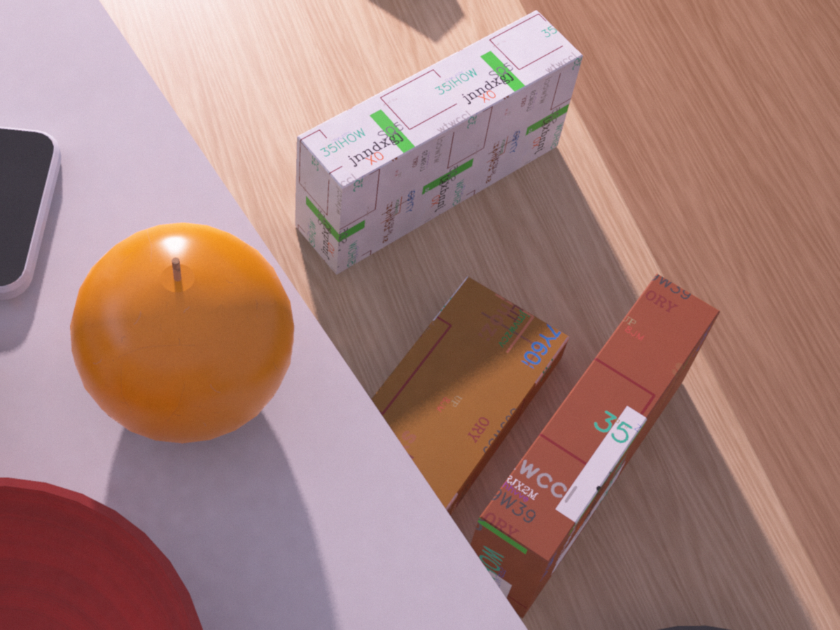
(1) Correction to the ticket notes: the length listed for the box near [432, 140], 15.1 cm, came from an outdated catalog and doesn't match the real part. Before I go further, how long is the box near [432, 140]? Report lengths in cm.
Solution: It's 19.1 cm long.
